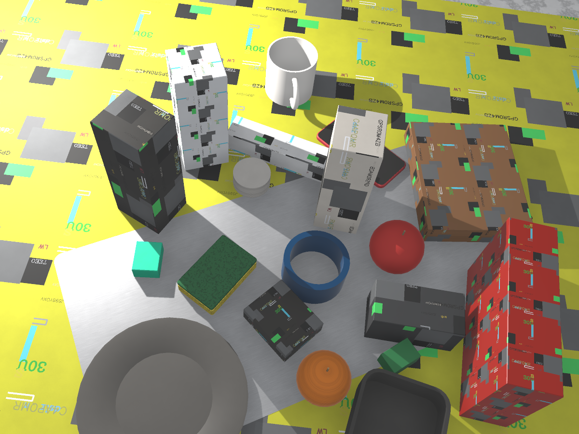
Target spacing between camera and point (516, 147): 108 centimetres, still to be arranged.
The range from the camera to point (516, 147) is 101 centimetres.
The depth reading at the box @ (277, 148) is 92 centimetres.
